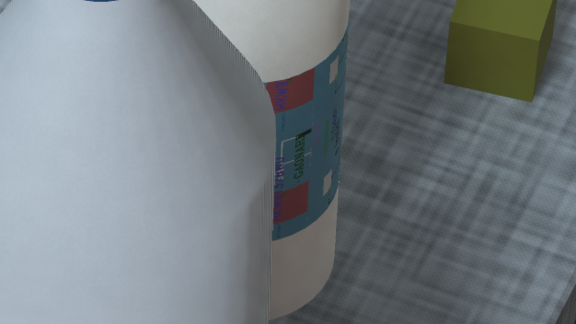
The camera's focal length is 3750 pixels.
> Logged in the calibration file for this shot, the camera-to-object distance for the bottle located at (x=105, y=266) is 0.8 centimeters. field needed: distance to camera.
Roughly 92.4 centimeters. The 0.8 centimeters figure must have the wrong number or unit.
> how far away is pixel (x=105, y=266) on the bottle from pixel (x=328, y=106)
23.5 centimeters
